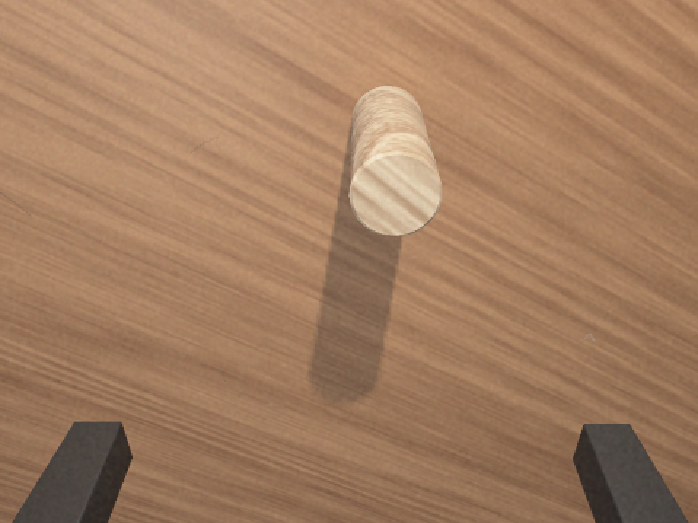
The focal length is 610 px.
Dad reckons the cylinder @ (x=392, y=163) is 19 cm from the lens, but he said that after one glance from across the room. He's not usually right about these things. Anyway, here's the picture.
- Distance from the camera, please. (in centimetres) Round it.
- 17 cm
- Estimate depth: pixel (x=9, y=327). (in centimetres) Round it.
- 29 cm
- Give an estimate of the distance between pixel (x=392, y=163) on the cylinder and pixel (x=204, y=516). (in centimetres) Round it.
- 28 cm
